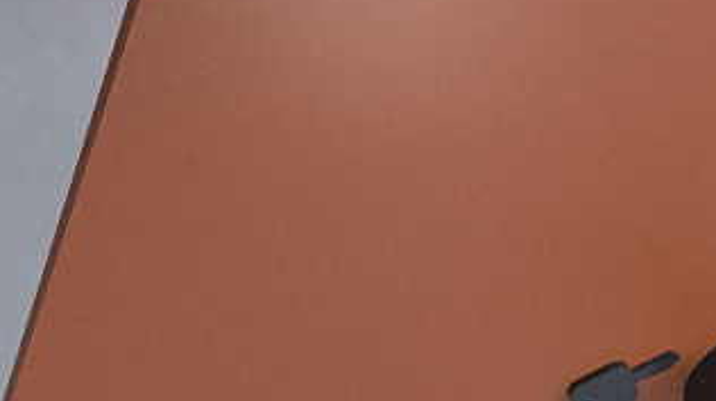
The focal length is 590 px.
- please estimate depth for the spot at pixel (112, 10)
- About 88.1 cm.
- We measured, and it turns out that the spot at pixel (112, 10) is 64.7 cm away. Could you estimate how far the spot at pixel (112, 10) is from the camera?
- That's 64.7 cm.
